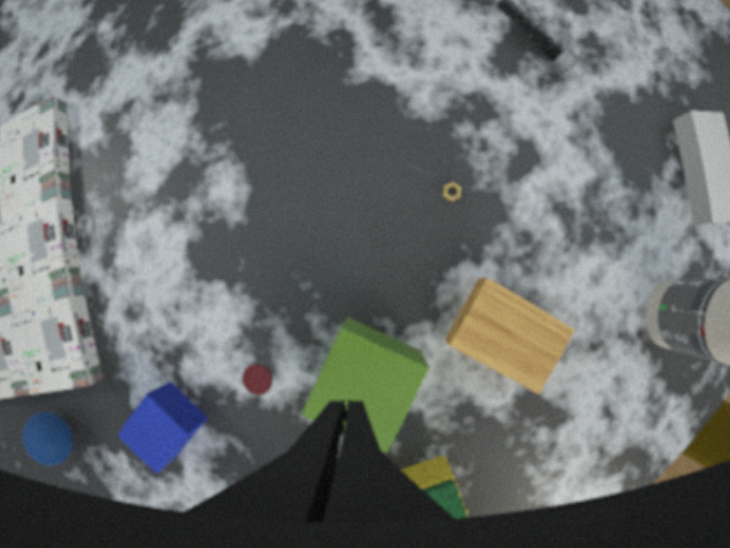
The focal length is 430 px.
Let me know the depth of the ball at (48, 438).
Approx. 22.8 centimetres
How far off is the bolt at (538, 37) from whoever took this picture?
Approx. 23.5 centimetres
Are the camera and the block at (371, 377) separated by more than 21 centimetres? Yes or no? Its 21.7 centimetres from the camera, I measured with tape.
Yes
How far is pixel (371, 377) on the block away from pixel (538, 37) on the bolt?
Approx. 24.5 centimetres
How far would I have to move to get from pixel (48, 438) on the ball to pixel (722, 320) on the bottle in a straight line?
Approx. 44.1 centimetres
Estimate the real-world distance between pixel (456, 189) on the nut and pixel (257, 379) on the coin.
Approx. 17.4 centimetres
